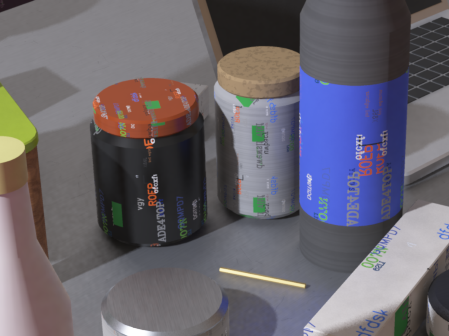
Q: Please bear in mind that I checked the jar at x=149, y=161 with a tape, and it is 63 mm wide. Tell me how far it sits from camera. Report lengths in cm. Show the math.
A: Actual size: about 6.3 cm (your figure)
Endpoints: (93, 164), (205, 160)
Apparent size = sqrt((205 - 93)^2 + (164 - 160)^2) = 112 px
Focal length: about 1320 px
Distance = focal length * actual size / apparent size = 1320 * 6.3 / 112 = 74.2 cm
